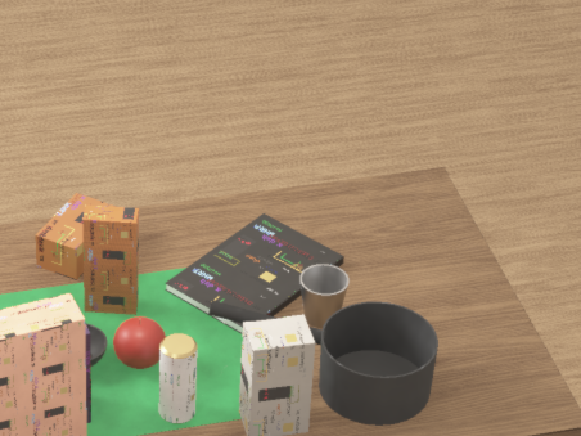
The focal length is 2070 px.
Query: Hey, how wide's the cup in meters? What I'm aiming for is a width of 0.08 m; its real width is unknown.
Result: Somewhere near 0.07 m.
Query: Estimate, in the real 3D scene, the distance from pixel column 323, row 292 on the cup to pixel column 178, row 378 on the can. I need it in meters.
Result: About 0.36 m.
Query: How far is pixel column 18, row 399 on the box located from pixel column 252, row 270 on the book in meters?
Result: Roughly 0.61 m.
